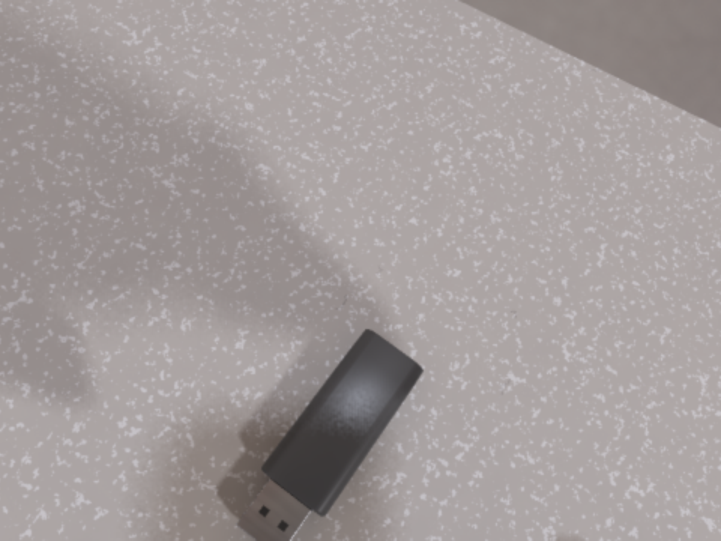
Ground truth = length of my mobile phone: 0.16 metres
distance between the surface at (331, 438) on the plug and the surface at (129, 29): 0.136 metres.
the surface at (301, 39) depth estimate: 0.187 metres.
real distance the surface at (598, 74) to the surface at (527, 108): 0.031 metres.
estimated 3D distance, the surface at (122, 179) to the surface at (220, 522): 0.093 metres.
